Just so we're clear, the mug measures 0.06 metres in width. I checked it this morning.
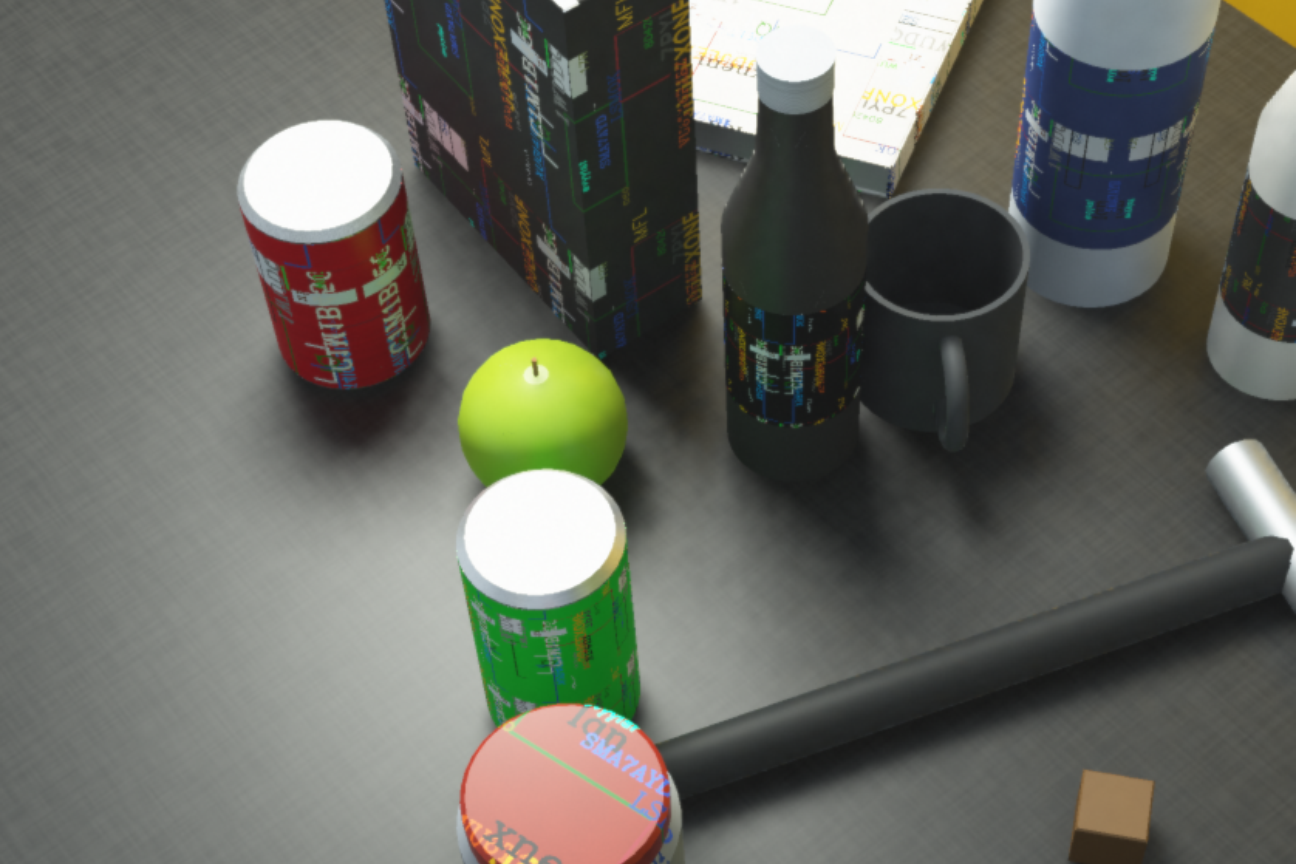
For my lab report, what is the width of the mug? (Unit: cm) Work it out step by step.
Physical size: about 6.0 cm (given)
There's nothing to calculate: the width is 6.0 cm.
